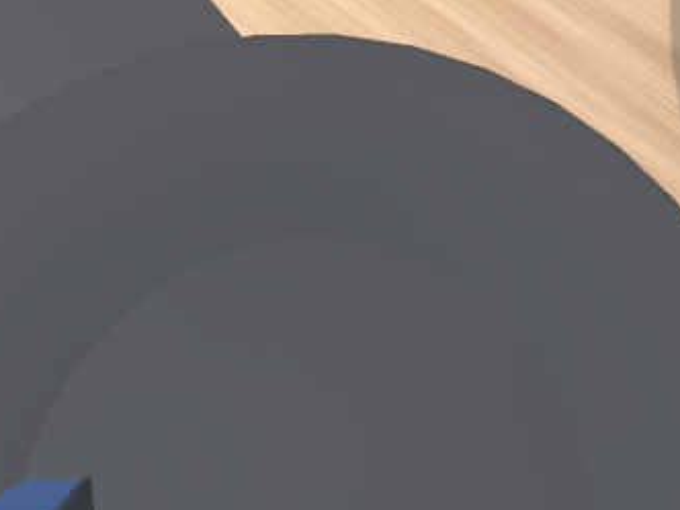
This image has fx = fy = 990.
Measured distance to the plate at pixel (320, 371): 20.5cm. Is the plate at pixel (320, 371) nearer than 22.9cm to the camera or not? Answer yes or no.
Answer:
Yes
